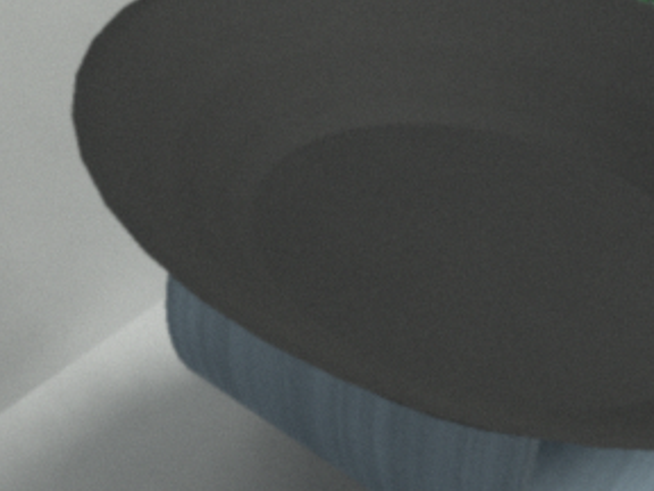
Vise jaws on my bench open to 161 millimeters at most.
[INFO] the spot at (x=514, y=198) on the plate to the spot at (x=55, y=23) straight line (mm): 121
